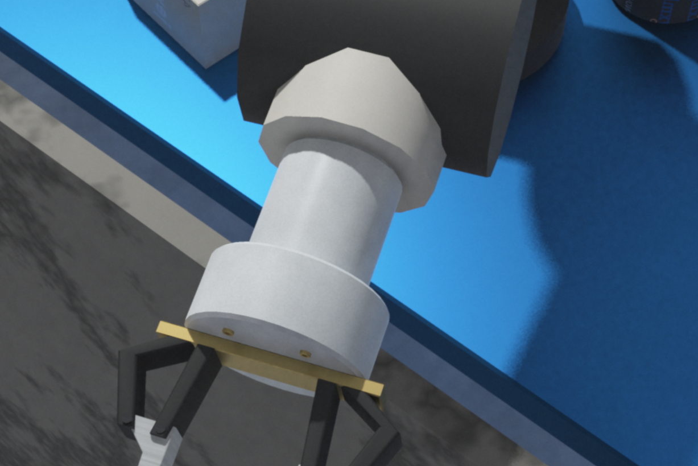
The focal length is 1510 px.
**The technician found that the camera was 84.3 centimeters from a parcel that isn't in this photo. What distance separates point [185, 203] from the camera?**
174.5 centimeters

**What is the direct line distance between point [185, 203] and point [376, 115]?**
111.9 centimeters

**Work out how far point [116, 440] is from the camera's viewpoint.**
110.9 centimeters

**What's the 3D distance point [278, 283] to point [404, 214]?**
32.9 centimeters

